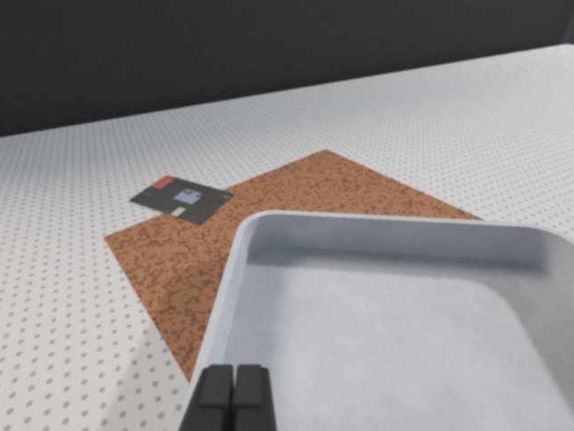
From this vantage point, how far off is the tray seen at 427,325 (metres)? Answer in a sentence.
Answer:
The distance from the camera to the tray seen at 427,325 is 0.199 m.
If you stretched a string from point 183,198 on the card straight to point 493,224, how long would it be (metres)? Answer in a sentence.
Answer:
The distance from point 183,198 on the card to point 493,224 is 0.246 m.
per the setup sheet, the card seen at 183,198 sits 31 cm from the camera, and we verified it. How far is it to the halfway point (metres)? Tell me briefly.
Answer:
Going by the figure you gave, it's 0.155 m.
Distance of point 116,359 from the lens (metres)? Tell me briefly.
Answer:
The camera sees point 116,359 at a depth of 0.18 m.
